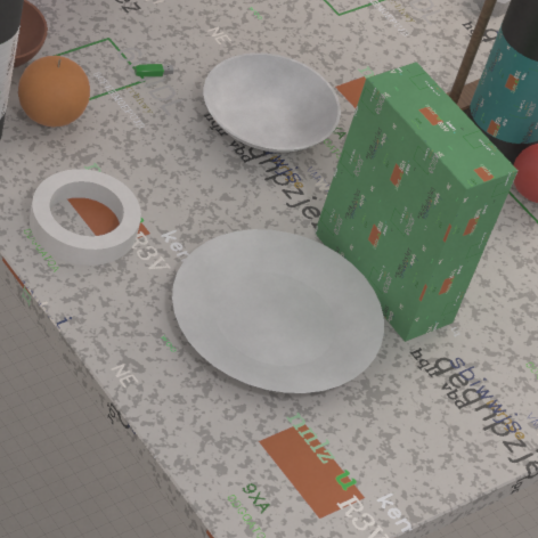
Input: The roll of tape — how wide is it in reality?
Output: 0.1 m
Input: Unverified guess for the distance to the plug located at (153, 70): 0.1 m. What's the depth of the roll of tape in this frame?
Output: 2.1 m
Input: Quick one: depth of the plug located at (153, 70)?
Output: 2.3 m
